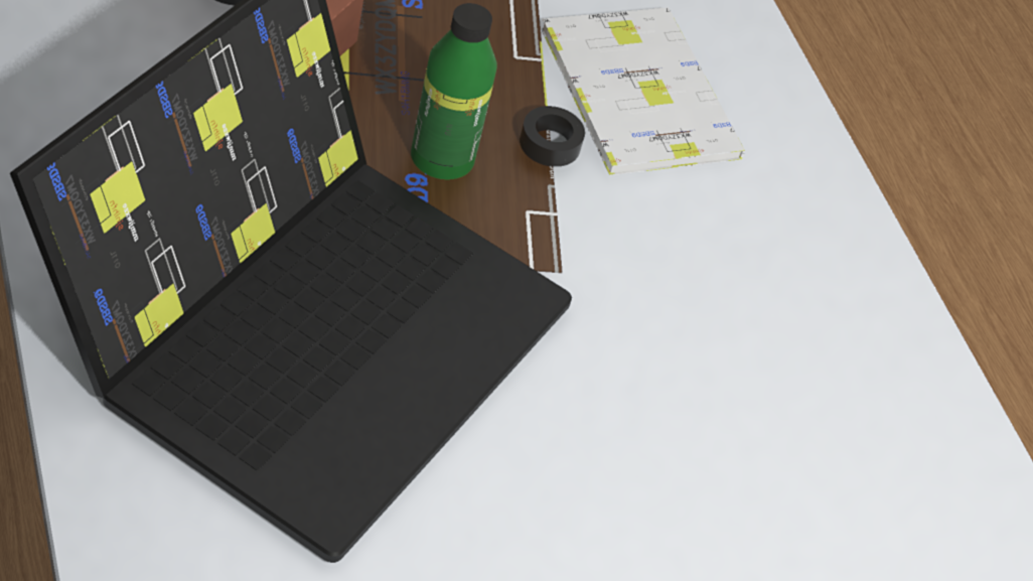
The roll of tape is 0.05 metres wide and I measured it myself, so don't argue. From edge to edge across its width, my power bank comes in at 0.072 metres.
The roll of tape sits 1.47 metres from the camera.
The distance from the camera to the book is 1.55 metres.
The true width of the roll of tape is 0.05 metres.
